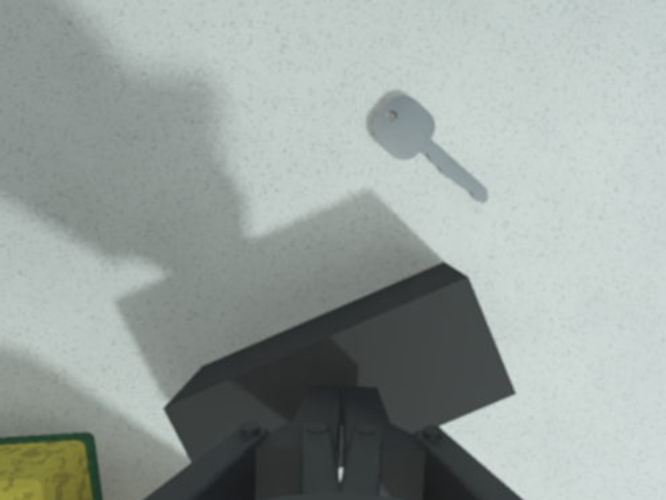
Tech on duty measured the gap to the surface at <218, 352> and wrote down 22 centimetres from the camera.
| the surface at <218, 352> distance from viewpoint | 22 centimetres |
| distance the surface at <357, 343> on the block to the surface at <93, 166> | 14 centimetres |
